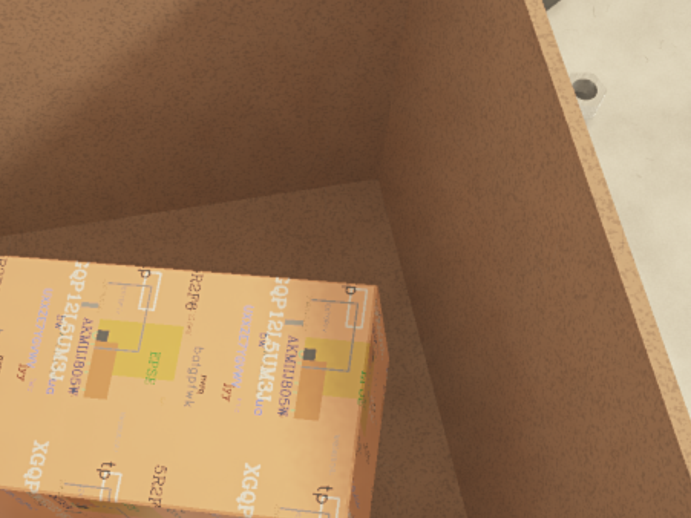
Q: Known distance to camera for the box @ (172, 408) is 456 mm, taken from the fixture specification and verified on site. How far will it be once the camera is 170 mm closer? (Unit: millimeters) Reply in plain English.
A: That would be 286 mm.
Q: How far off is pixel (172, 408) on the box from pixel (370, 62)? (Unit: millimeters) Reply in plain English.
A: The segment joining pixel (172, 408) on the box and pixel (370, 62) has a length of 258 mm.
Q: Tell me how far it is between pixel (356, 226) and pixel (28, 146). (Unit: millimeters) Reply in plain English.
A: From pixel (356, 226) to pixel (28, 146) it is 207 mm.
